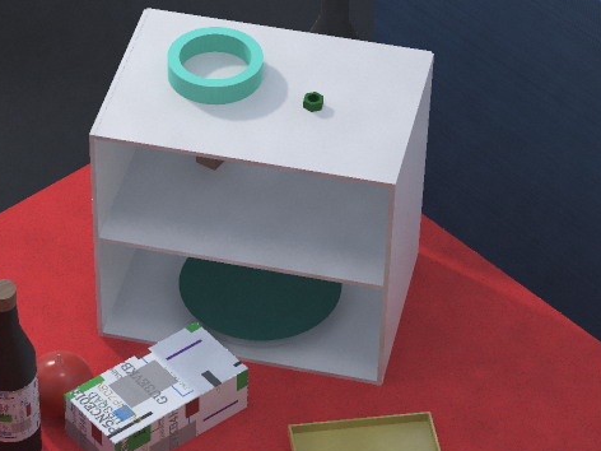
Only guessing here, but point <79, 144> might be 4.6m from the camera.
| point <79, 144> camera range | 4m |
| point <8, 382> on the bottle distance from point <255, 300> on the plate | 0.4m |
